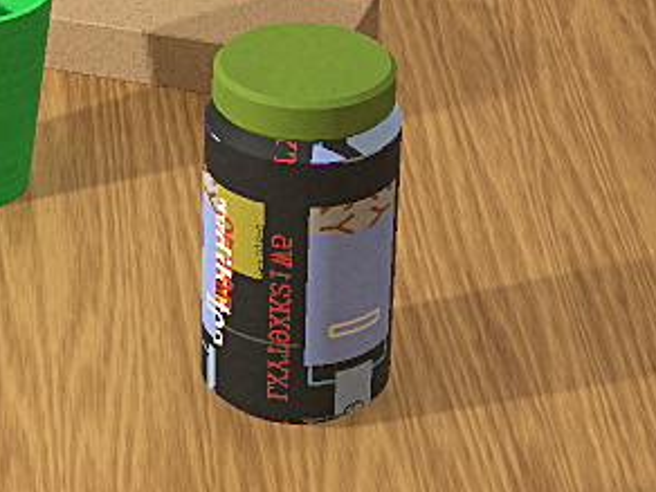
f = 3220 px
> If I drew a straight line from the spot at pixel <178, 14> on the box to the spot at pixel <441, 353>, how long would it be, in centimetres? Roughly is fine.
23 centimetres
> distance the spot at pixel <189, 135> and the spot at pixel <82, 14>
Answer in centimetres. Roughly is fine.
8 centimetres
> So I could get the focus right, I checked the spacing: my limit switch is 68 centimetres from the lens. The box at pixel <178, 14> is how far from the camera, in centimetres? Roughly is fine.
129 centimetres
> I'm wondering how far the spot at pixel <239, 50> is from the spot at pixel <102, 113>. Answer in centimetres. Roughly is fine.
23 centimetres
